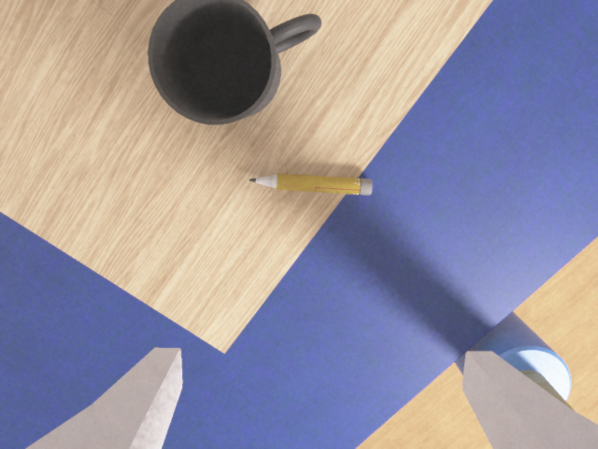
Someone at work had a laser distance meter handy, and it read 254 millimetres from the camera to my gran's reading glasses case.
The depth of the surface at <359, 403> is 495 millimetres.
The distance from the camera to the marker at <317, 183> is 424 millimetres.
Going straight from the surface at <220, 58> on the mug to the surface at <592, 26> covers 314 millimetres.
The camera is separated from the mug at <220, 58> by 408 millimetres.
